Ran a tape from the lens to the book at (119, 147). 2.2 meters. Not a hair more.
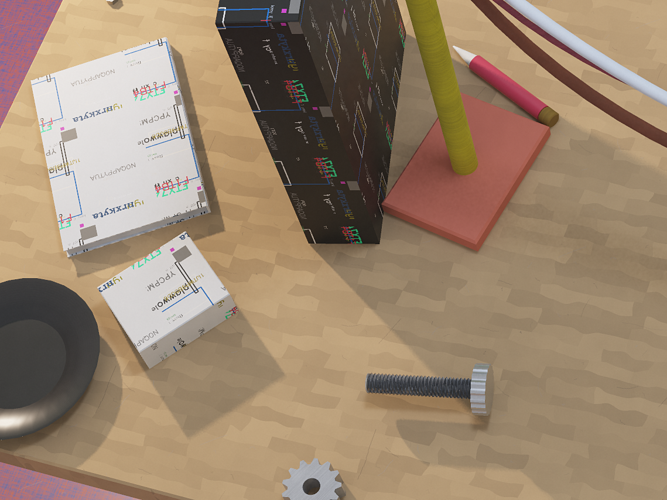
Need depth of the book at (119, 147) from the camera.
2.2 meters.
